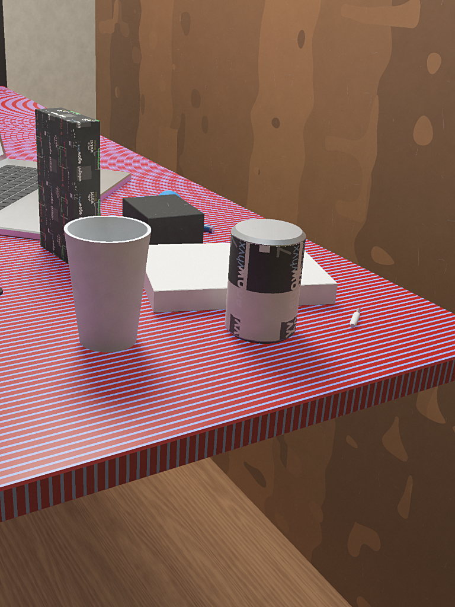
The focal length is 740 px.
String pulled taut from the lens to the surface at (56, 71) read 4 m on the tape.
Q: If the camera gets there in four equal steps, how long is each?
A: 1 m
